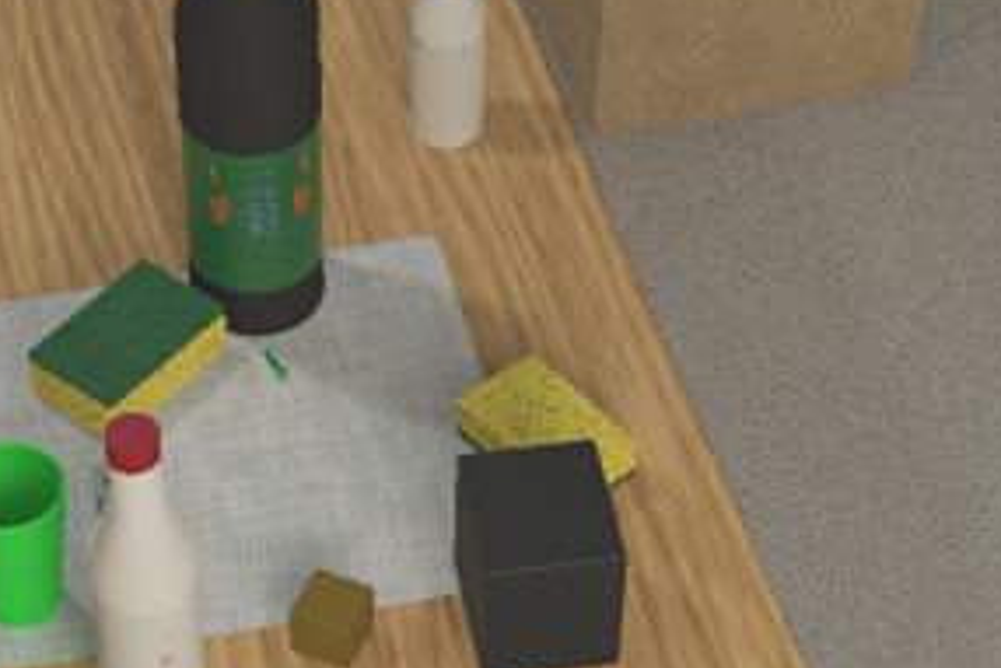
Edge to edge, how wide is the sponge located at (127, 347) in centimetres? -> 8
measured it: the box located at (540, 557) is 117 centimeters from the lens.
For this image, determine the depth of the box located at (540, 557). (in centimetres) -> 117
